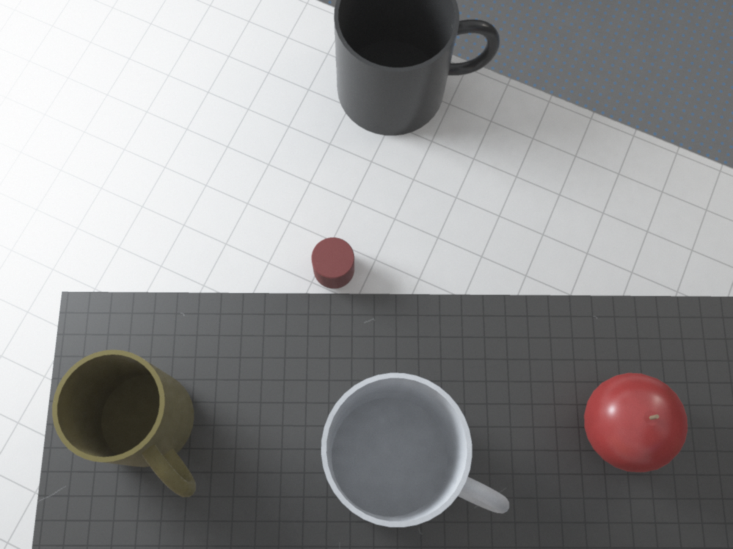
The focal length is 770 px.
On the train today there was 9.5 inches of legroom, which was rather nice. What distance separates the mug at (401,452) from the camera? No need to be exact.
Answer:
Approximately 22 inches
